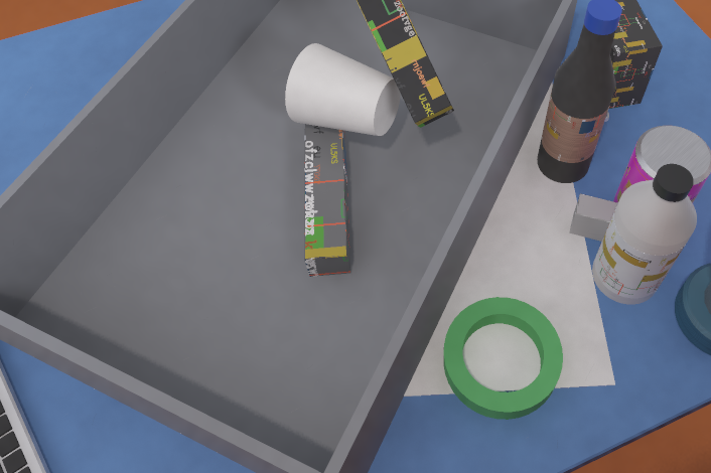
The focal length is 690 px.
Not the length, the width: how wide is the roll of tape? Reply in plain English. The width across the roll of tape works out to 4.4 in.
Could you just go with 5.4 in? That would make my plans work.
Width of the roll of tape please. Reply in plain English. Measured across, the roll of tape comes to 4.4 in.
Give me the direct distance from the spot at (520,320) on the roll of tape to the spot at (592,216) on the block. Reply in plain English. As the crow flies, the spot at (520,320) on the roll of tape to the spot at (592,216) on the block is 5.2 in.
